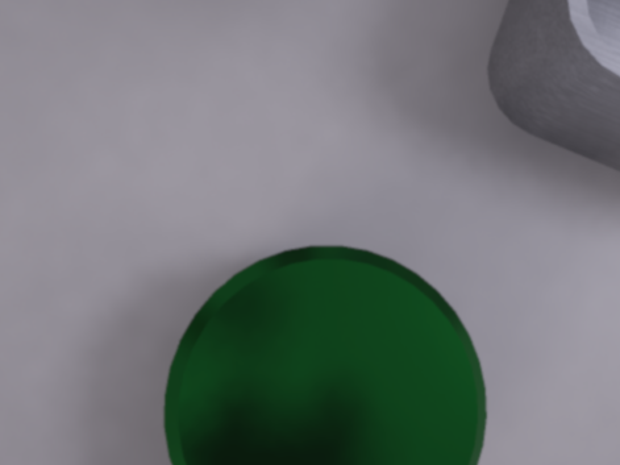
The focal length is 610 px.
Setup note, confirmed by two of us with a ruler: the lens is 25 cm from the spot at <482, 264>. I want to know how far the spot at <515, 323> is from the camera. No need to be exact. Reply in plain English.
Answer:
25 cm.
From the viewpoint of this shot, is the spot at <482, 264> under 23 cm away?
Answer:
No.
